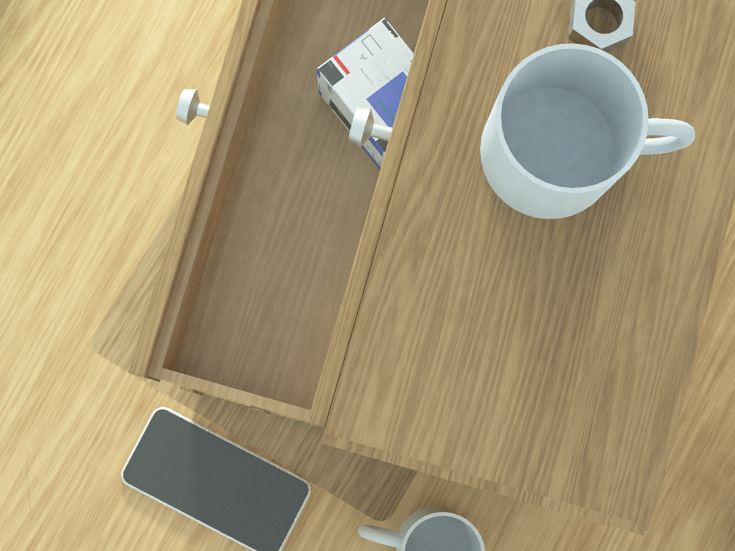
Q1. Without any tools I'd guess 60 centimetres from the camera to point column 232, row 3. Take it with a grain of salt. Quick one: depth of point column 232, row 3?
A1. 127 centimetres.

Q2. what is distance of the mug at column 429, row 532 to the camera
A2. 121 centimetres.

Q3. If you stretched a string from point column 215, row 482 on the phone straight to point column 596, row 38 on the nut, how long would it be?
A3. 56 centimetres.

